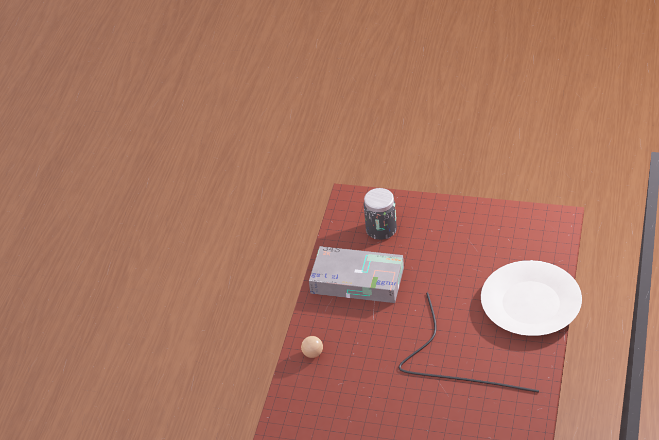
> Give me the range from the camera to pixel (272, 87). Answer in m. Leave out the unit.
4.65
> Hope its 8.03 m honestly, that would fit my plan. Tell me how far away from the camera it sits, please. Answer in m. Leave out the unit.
4.65
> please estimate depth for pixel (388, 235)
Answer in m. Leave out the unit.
2.9
